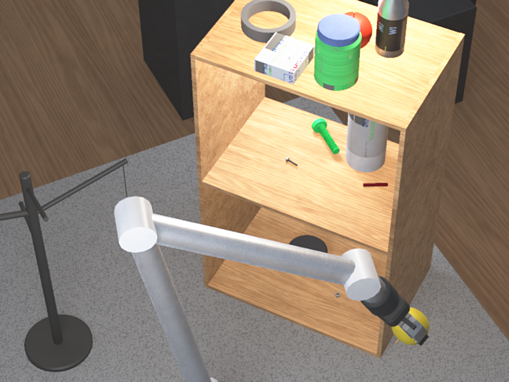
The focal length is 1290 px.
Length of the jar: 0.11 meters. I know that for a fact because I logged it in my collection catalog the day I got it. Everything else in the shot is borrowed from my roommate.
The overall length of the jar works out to 0.11 meters.
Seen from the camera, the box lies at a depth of 1.89 meters.
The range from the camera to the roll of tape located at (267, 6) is 1.99 meters.
